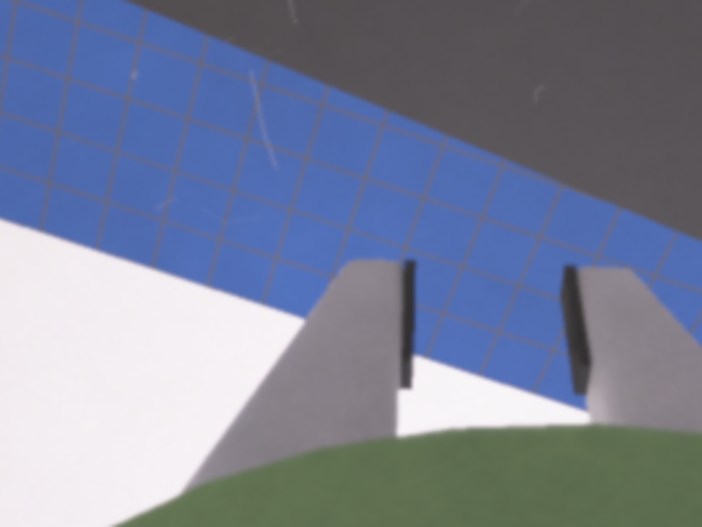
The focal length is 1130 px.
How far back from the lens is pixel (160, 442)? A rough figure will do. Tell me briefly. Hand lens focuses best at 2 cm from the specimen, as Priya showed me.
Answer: 120 cm or so.
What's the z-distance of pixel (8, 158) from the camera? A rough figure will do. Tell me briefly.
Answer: 33 cm or so.
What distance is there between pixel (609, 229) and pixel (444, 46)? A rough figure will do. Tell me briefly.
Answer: About 7 cm apart.
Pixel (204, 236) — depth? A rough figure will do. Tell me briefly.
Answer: 33 cm.
